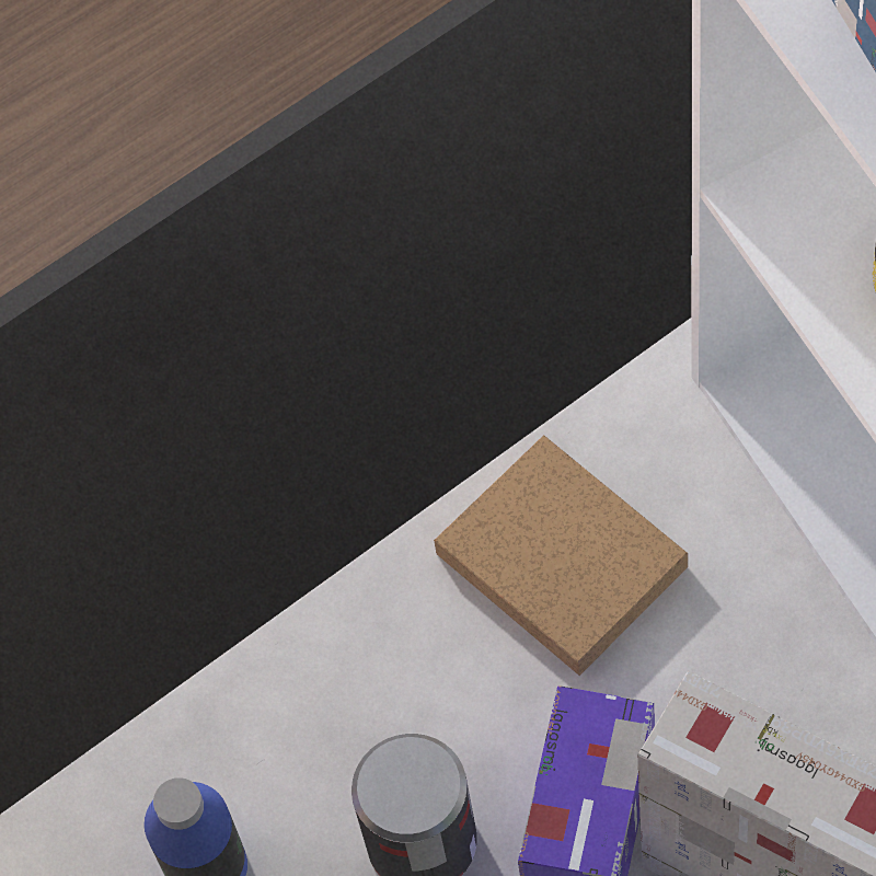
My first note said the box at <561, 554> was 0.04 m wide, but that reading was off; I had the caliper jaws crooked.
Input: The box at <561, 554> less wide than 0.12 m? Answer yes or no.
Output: No.
